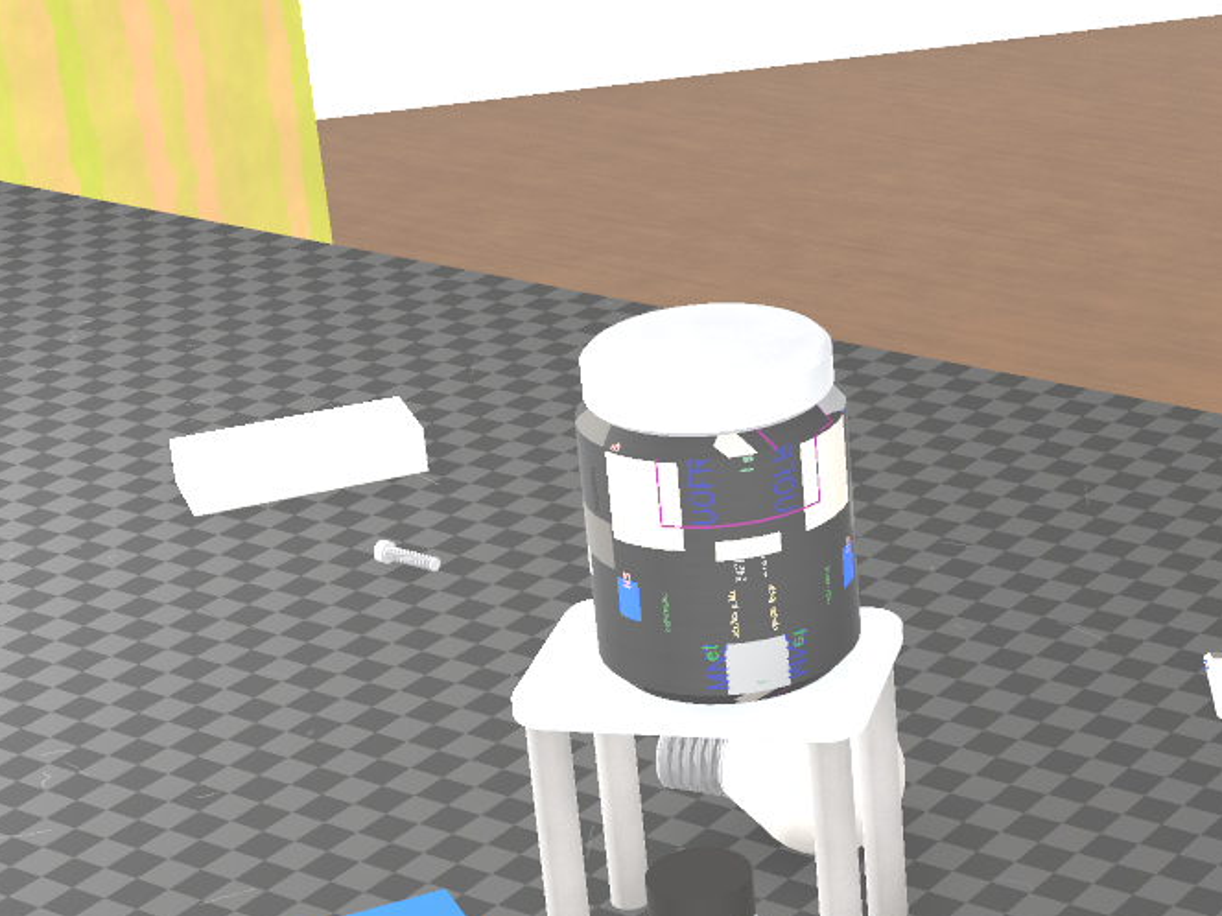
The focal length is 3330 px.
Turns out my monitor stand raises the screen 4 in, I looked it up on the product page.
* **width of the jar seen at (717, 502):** 3.1 in
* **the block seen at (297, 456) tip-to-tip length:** 4.2 in
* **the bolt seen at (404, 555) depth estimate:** 54.1 in
